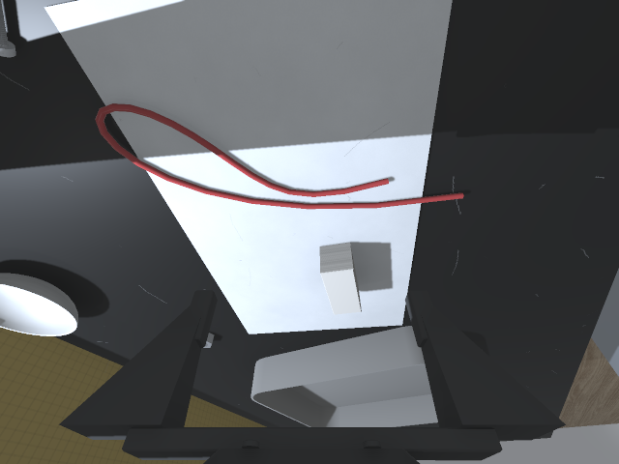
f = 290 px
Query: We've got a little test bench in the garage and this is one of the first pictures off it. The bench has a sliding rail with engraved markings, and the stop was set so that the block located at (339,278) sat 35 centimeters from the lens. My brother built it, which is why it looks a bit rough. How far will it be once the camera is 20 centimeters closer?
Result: Going by the figure you gave, it's 15 centimeters.
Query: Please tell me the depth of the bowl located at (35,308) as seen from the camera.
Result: The camera is 47.9 centimeters from the bowl located at (35,308).
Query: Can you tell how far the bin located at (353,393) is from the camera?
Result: 77.9 centimeters from the camera.
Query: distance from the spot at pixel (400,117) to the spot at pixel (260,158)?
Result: 13.5 centimeters
